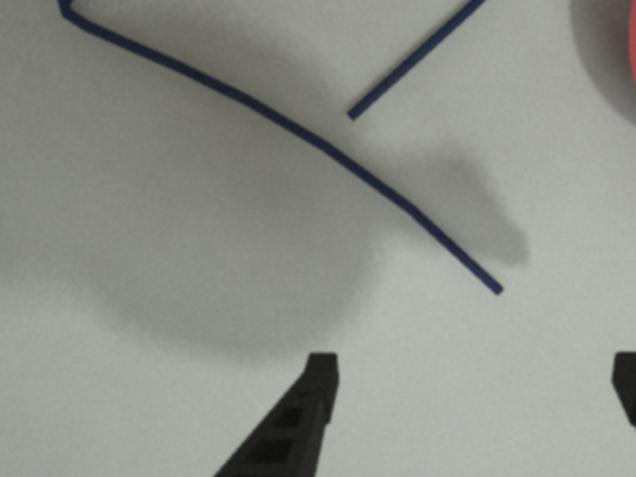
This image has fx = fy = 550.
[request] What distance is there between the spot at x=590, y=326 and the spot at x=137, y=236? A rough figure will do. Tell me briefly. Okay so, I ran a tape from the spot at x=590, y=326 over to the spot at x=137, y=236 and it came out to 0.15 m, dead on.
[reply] Straight line: 0.15 m.
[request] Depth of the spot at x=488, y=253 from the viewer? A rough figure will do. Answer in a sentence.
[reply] It's 0.17 m away.
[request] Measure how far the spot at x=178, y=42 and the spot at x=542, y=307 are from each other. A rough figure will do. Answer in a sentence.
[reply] I get 0.14 m.
